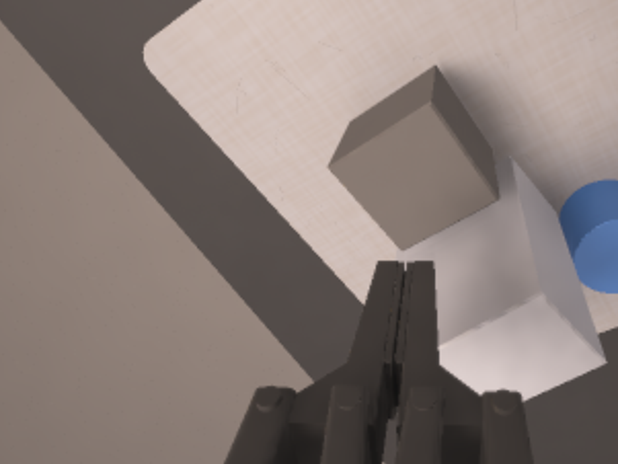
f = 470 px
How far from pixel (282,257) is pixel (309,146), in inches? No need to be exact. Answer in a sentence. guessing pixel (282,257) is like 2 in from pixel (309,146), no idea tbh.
In the real scene, pixel (309,146) and pixel (282,257) are separated by 3 in, point to point.
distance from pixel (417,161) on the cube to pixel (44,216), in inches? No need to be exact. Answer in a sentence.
A straight line from pixel (417,161) on the cube to pixel (44,216) would be 60 in long.
